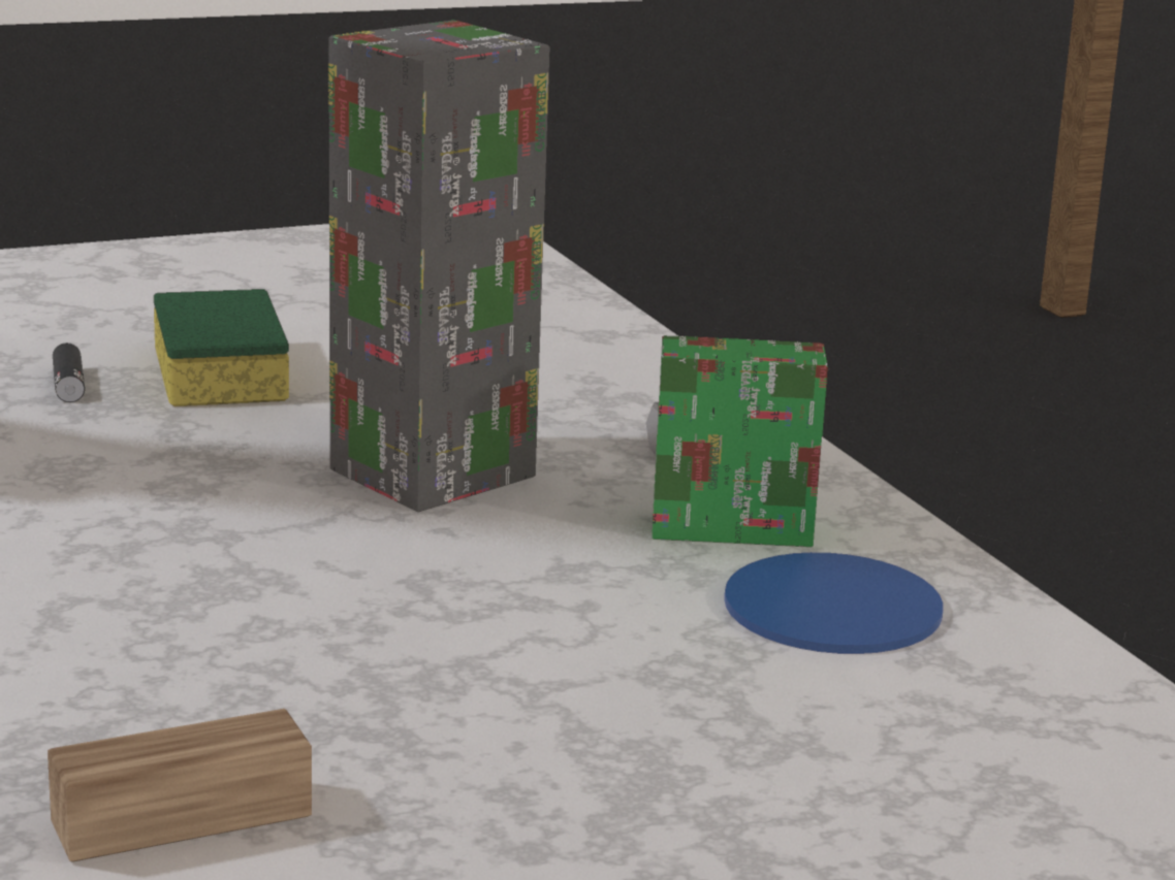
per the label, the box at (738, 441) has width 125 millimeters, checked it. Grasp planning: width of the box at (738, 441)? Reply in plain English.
125 millimeters, as you mentioned.
